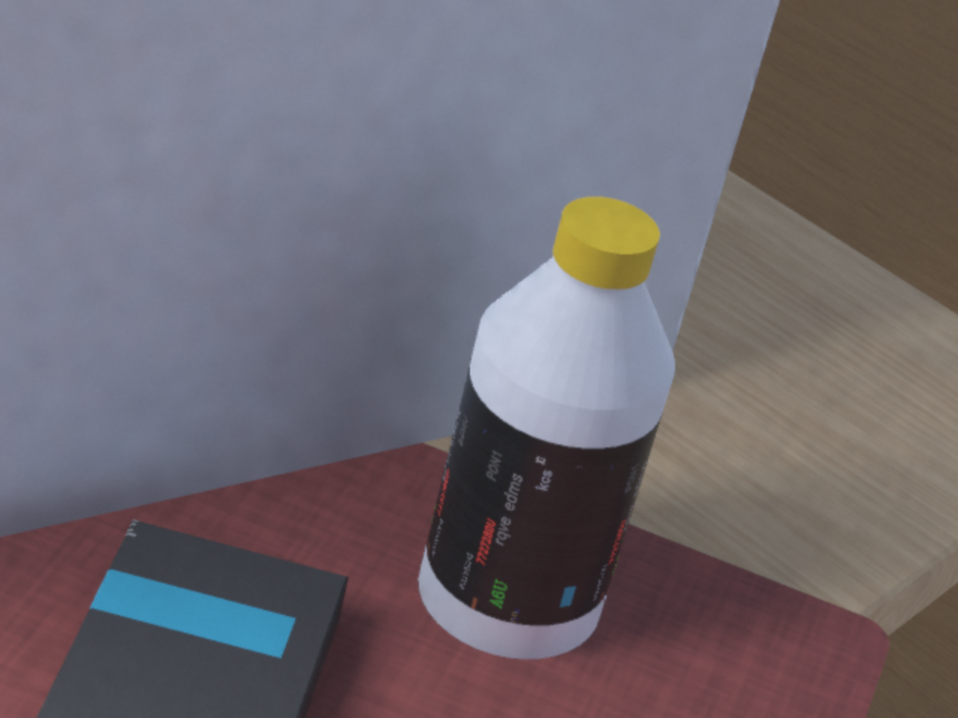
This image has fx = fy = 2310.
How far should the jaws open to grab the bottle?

The bottle has a width of 0.06 m.

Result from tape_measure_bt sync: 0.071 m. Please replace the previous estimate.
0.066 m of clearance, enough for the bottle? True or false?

False

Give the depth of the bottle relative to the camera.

The camera is separated from the bottle by 0.822 m.

